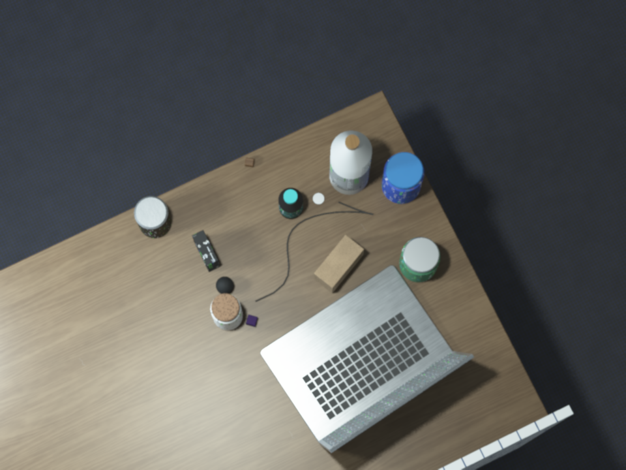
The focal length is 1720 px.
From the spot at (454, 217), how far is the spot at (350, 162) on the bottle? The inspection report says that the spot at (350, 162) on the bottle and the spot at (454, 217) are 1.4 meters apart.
1.4 meters.
